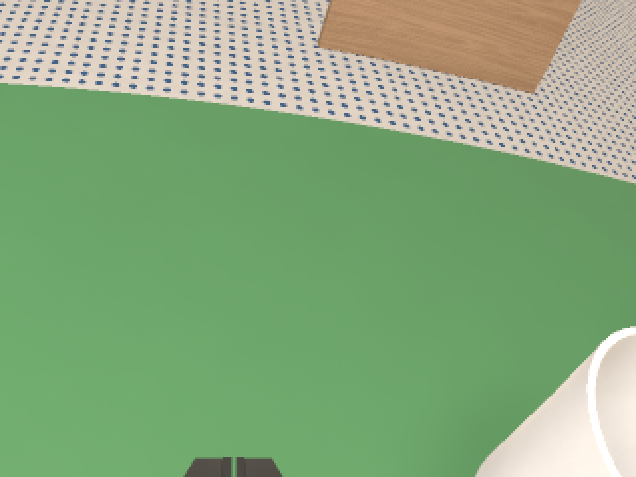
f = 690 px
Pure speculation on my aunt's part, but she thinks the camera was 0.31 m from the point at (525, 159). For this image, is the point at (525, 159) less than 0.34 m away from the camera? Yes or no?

No.

